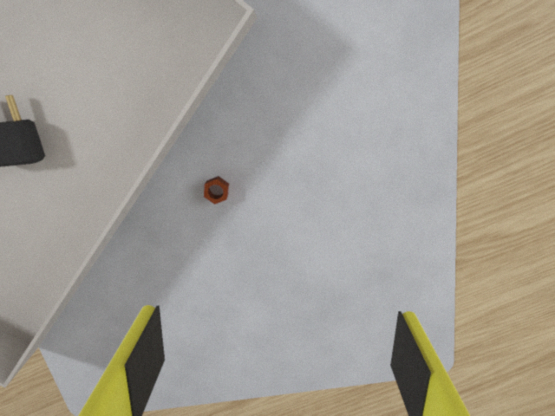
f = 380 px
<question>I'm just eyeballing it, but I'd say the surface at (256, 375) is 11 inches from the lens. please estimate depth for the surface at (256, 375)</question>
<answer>13 inches</answer>
